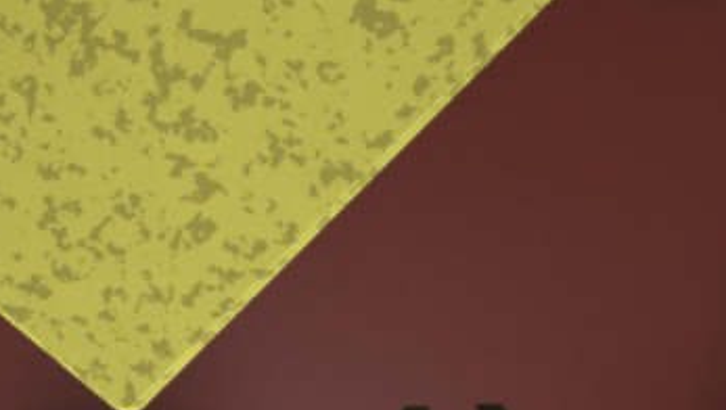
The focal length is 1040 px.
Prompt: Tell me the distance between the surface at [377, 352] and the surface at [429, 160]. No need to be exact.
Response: 4 centimeters

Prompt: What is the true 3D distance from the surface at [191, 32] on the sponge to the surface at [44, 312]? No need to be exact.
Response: 6 centimeters

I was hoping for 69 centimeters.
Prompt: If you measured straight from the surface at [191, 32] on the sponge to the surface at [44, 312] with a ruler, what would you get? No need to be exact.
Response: 6 centimeters

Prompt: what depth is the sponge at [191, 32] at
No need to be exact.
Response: 17 centimeters

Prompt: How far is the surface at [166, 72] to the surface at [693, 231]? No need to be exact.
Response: 11 centimeters

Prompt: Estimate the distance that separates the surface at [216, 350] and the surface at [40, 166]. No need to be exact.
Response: 7 centimeters

